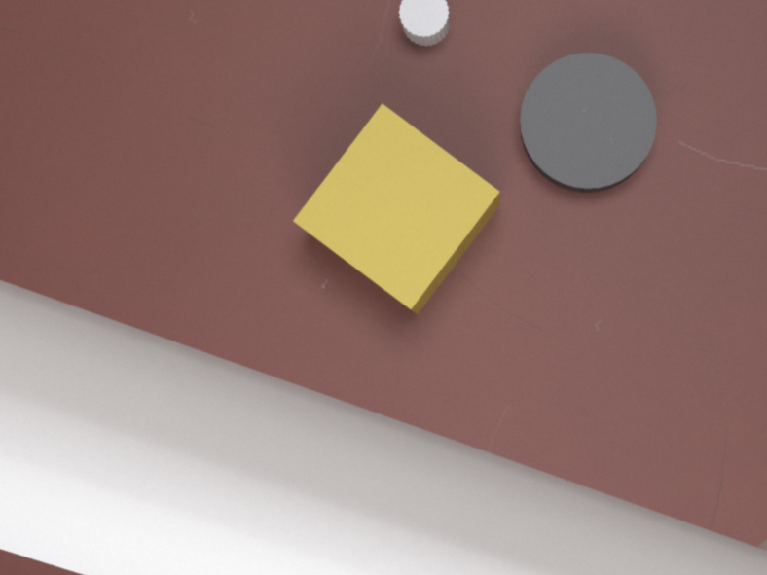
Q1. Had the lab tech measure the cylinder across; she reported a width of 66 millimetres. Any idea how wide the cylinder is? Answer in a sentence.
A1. Edge to edge, the cylinder spans 66 millimetres.

